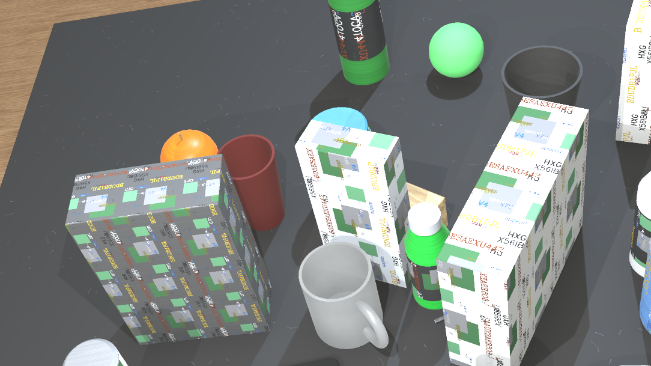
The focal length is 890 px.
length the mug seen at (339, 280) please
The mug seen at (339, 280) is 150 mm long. 150 mm
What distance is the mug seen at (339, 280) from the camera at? 1277 mm
